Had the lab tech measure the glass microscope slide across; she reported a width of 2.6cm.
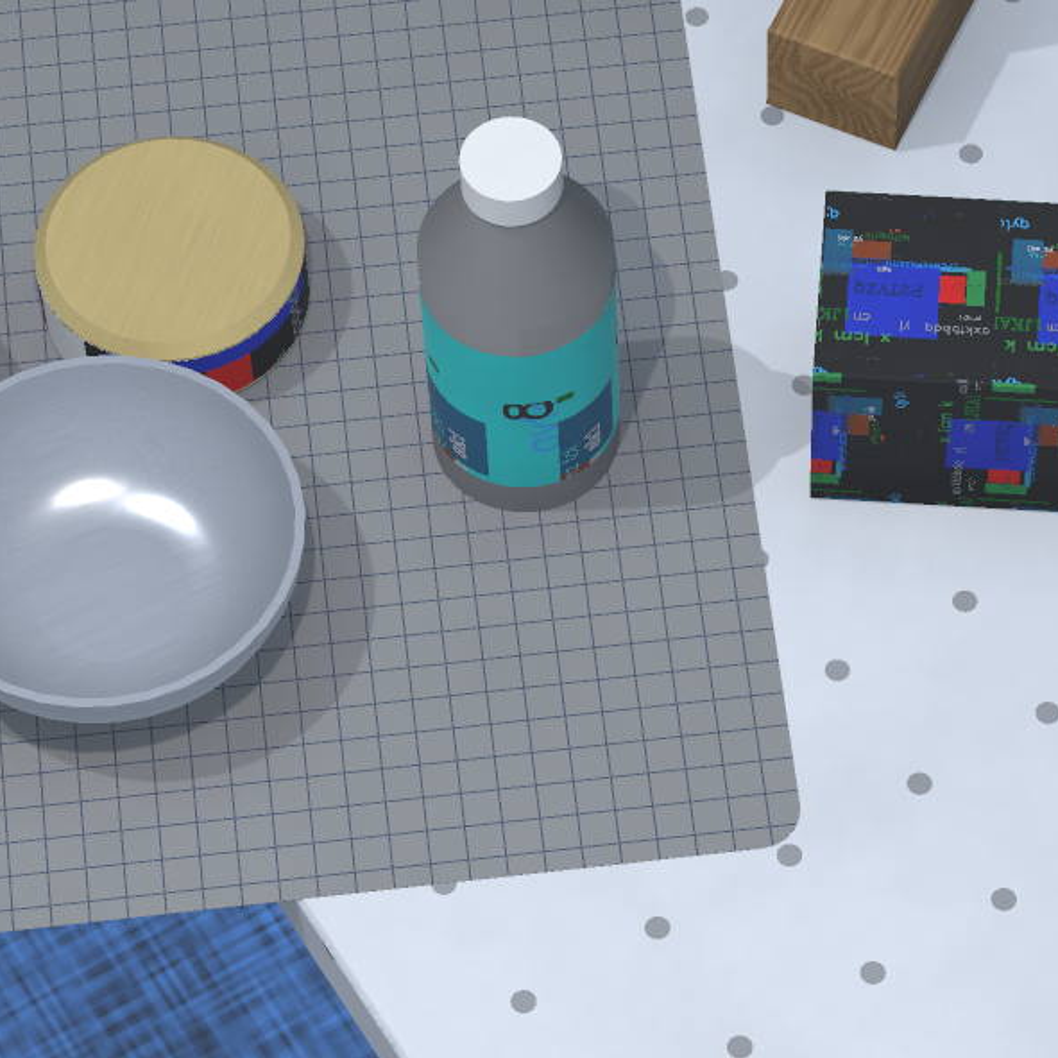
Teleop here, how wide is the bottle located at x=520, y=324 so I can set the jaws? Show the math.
Distance ≈ 172.3 cm
Opposite edges: (423, 317), (616, 310)
Apparent size = √((616 − 423)² + (317 − 310)²) = 193 px
Focal length ≈ 5750 px
Physical size = distance × apparent size ÷ focal length = 172.3 × 193 ÷ 5750 = 5.8 cm
